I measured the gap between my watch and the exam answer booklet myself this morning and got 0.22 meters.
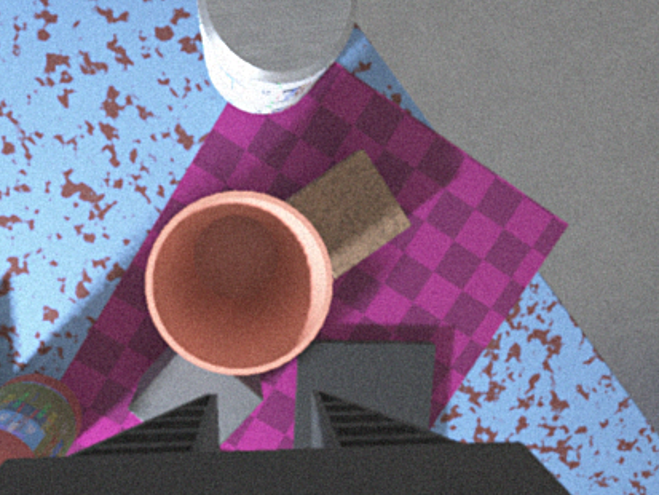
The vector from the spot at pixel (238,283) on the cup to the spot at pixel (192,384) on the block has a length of 0.08 meters.
